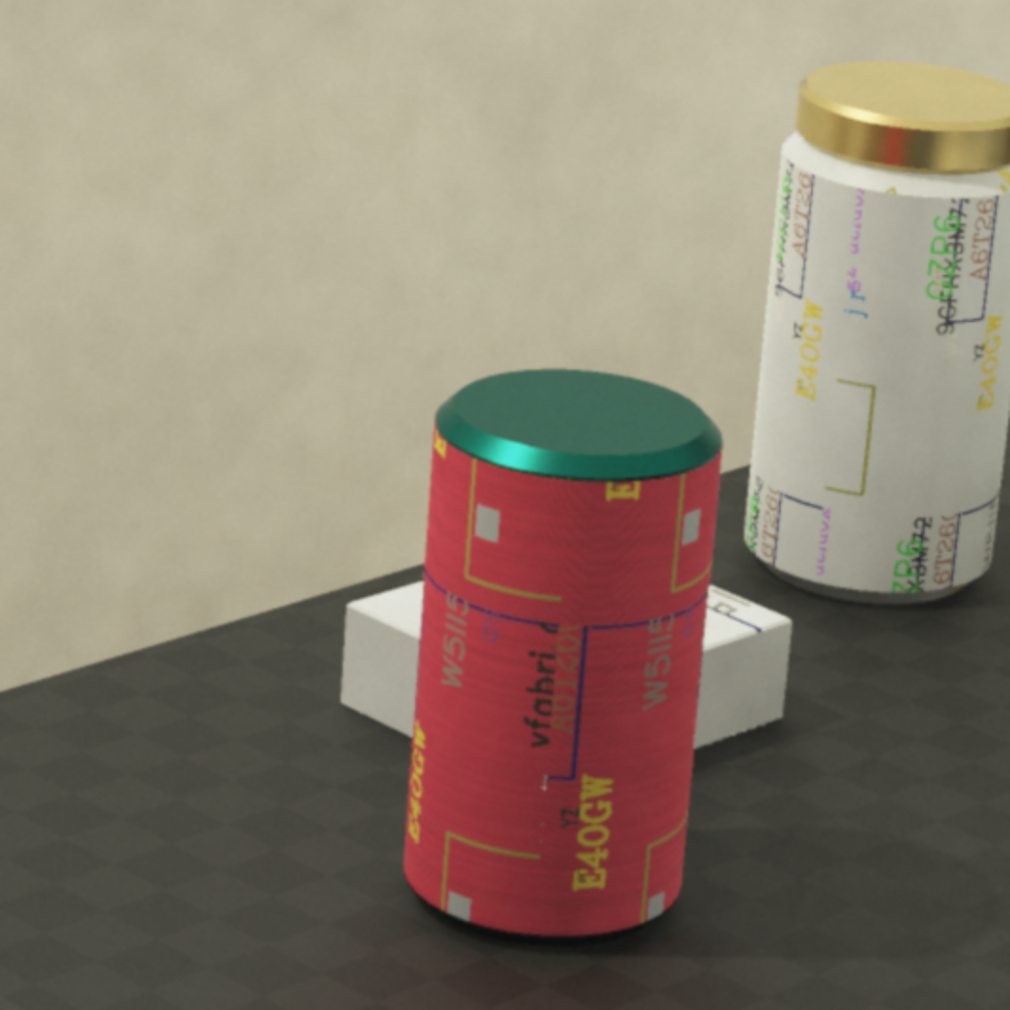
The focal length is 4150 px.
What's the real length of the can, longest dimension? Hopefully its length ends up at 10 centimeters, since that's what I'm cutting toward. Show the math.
Depth: about 96.2 cm
Opposite edges: (543, 944), (582, 371)
Apparent size = sqrt((582 - 543)^2 + (944 - 371)^2) = 574 px
Physical size = depth * apparent size / focal length = 96.2 * 574 / 4150 = 13.3 cm
